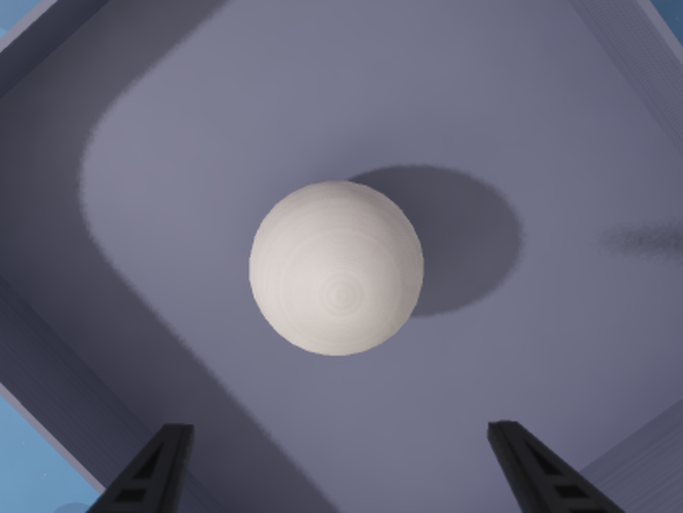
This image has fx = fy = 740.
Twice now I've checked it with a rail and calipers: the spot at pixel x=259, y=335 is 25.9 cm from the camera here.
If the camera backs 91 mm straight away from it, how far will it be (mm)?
That would be 350 mm.
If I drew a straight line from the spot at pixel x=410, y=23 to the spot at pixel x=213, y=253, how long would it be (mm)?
99 mm
